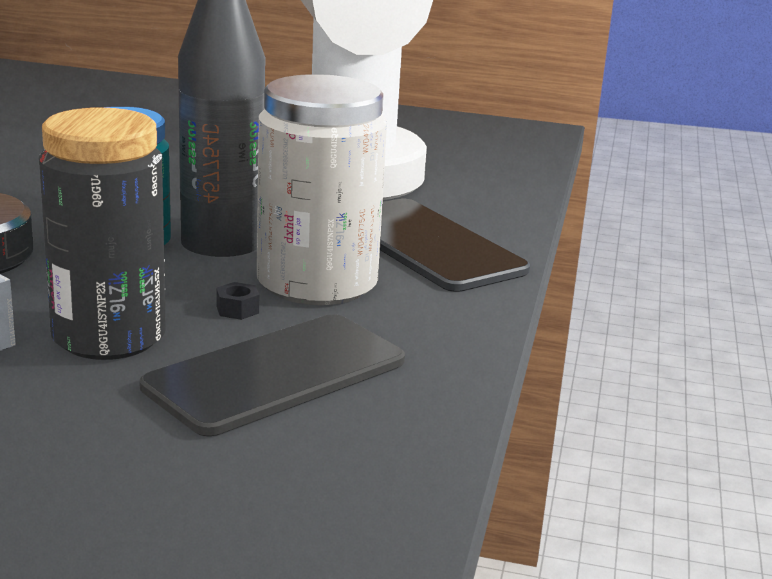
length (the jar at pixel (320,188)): 0.151 meters.
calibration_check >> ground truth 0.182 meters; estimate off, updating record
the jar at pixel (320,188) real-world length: 0.182 meters.
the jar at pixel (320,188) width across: 0.097 meters.
